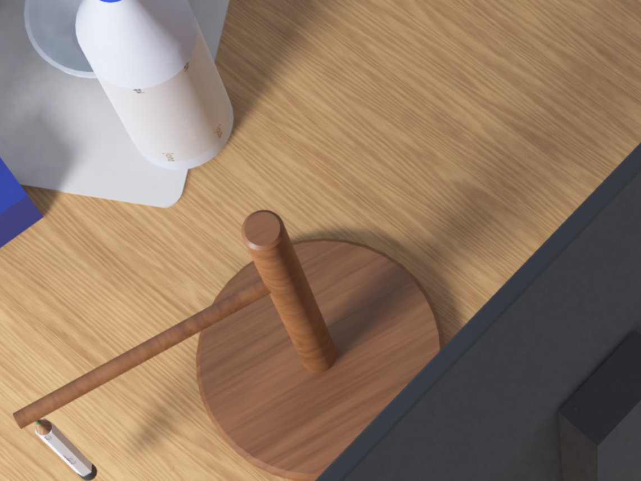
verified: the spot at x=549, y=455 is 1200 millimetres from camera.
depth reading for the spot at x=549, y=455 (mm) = 1200
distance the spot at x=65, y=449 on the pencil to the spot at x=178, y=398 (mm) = 147
